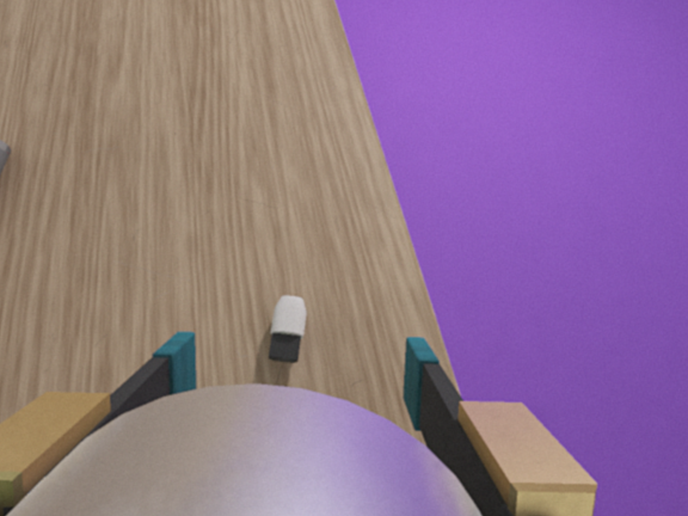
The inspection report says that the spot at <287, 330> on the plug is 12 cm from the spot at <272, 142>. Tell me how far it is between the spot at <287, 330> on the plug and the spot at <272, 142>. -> 12 cm
